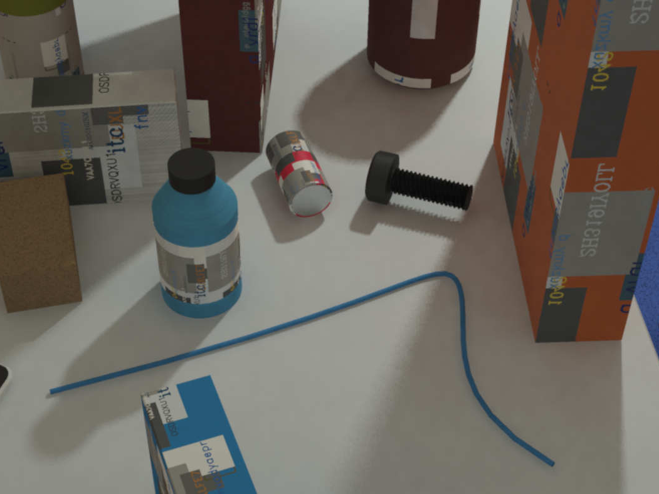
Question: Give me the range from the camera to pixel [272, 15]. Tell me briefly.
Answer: I'd estimate 105.5 cm.

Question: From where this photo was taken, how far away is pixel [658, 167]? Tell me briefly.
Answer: I'd say 77.6 cm.

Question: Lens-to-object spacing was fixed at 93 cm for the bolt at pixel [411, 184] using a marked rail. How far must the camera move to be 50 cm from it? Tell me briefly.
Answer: That would be 43 cm.

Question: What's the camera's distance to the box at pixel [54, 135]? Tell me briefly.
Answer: That's 89.6 cm.

